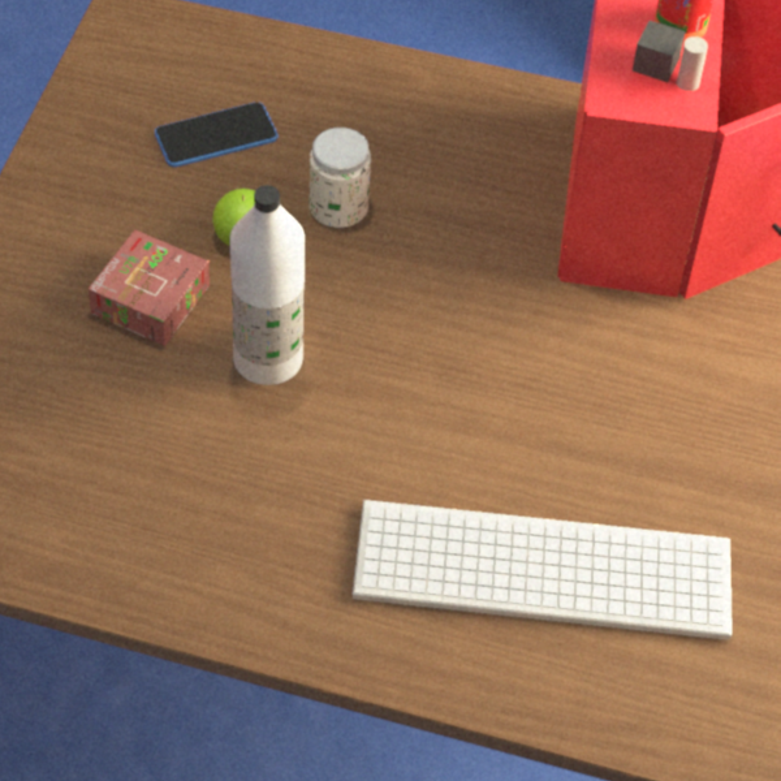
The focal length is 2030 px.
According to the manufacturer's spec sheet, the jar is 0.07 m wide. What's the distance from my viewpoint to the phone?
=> It's 2.57 m away.
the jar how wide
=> 0.07 m wide.
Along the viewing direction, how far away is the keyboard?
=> That's 2.15 m.
